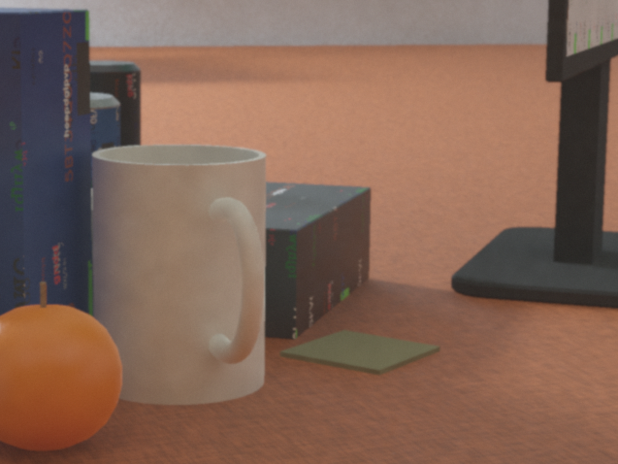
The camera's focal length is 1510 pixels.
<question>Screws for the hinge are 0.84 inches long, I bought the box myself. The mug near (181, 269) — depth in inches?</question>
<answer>approximately 26.3 inches</answer>
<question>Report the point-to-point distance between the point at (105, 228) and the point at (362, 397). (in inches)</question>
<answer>approximately 5.5 inches</answer>
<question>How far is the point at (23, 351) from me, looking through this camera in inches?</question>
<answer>approximately 23.1 inches</answer>
